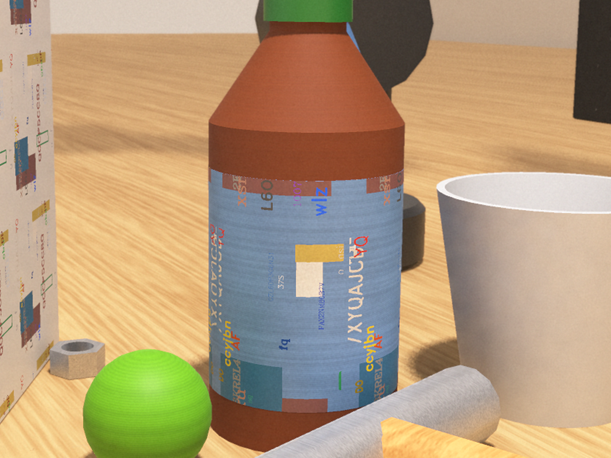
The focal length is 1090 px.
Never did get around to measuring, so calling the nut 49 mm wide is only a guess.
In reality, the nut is 21 mm wide.
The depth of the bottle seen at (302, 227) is 345 mm.
